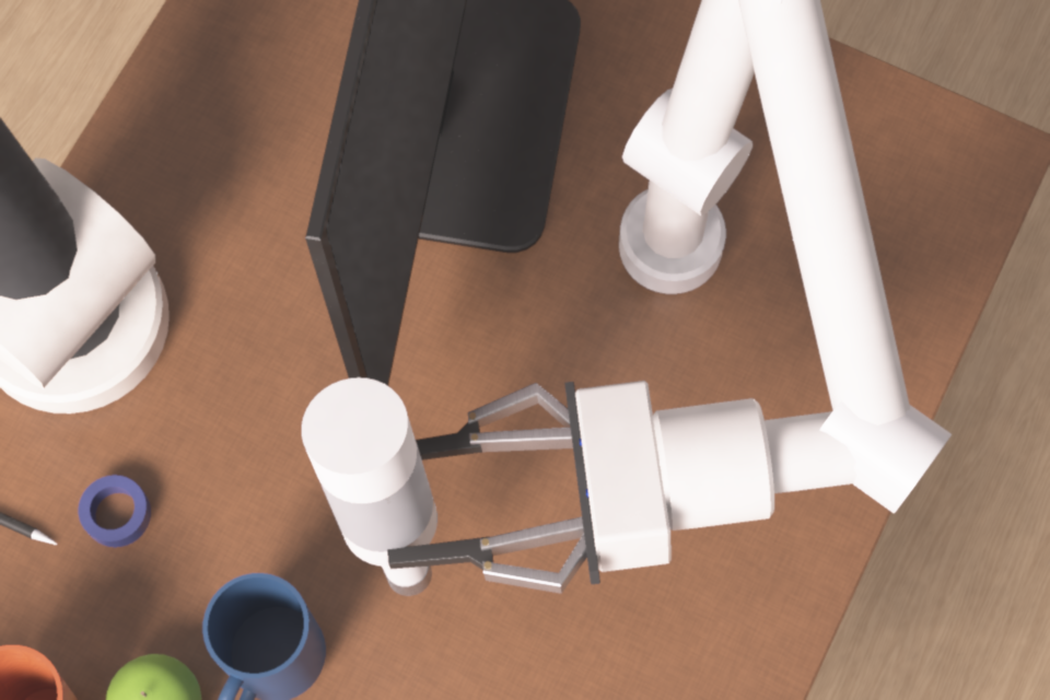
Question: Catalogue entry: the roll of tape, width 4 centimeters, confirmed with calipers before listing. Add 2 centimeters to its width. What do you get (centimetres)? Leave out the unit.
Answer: 6

